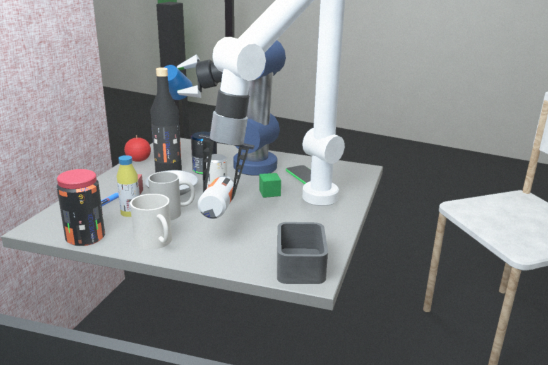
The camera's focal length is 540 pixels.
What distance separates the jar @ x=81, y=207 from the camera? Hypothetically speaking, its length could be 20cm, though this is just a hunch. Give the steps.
Real size: about 16.7 cm
Edge pixels: (75, 169), (86, 245)
Size in pixels = sqrt((86 - 75)^2 + (245 - 169)^2) = 77 px
Depth = focal length * real size / size in pixels = 540 * 16.7 / 77 = 117.1 cm
